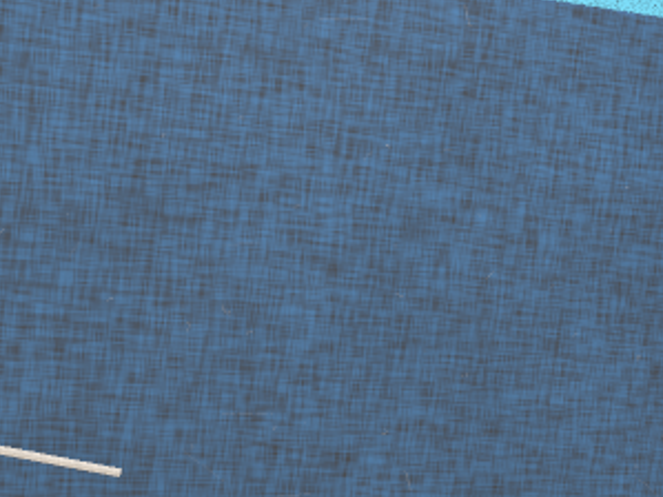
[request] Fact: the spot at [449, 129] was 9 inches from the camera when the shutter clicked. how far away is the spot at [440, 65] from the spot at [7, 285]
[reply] It comes to 5.1 inches.
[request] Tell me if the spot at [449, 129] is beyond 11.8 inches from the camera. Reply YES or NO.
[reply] NO
